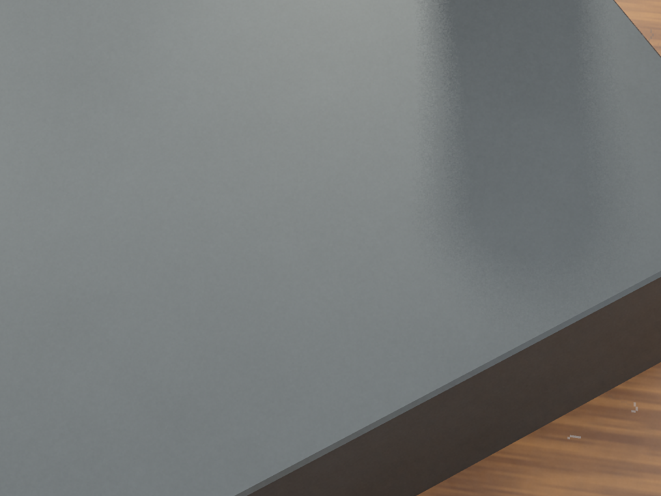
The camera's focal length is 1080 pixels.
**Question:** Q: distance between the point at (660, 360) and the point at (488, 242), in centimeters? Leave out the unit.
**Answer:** 9.4

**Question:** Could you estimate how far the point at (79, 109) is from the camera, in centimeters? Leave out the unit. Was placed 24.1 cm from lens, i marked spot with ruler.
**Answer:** 24.1

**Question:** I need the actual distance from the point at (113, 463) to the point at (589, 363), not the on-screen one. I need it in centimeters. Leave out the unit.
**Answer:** 11.7

